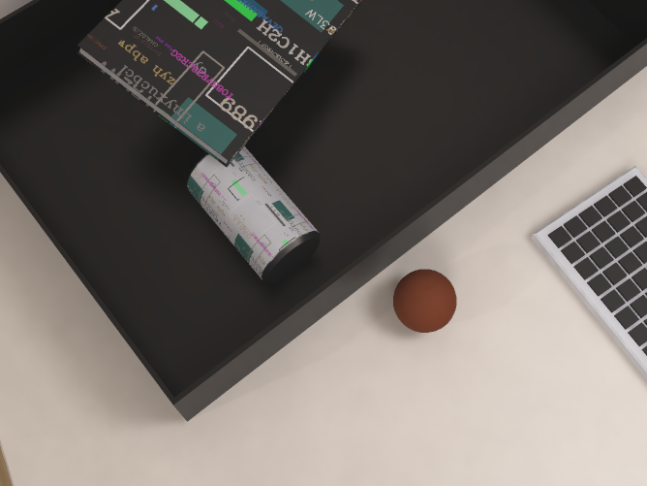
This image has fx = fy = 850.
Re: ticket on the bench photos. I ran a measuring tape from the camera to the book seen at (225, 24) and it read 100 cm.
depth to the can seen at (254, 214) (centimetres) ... 95.4
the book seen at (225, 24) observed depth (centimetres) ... 100
